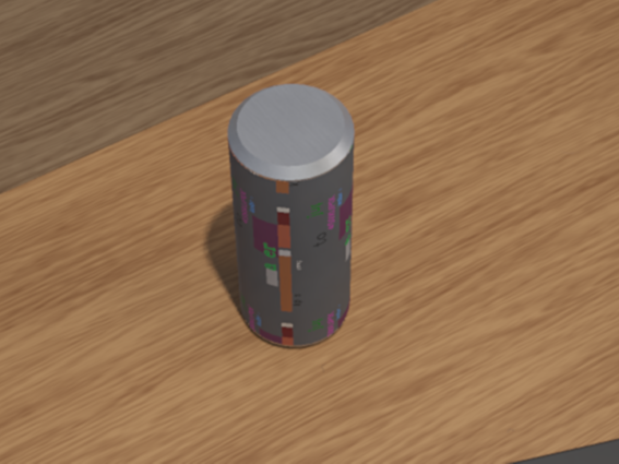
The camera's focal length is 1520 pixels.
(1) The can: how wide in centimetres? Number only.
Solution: 5.1
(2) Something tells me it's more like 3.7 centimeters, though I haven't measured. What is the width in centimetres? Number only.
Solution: 5.1
